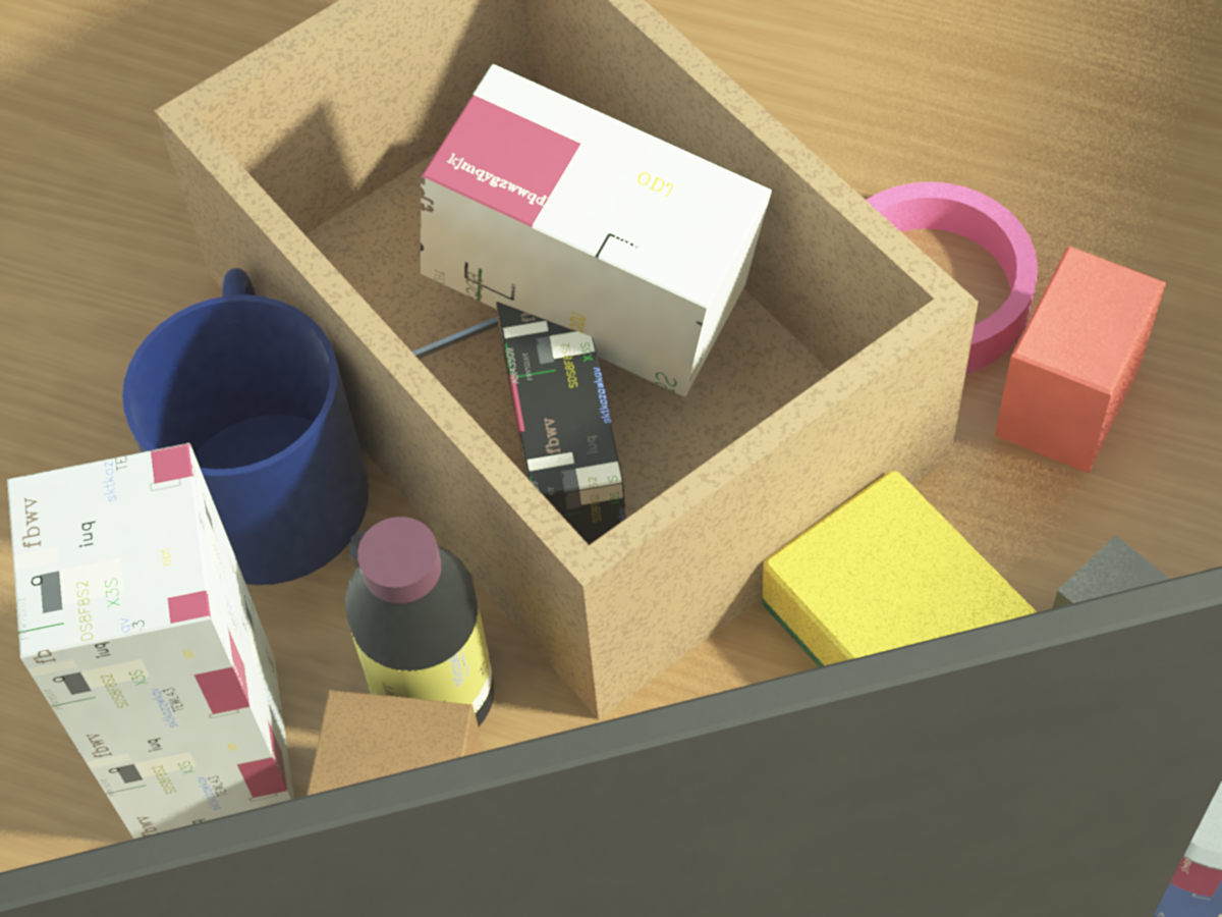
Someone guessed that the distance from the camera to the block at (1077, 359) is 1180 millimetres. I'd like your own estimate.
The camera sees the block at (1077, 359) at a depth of 914 millimetres.
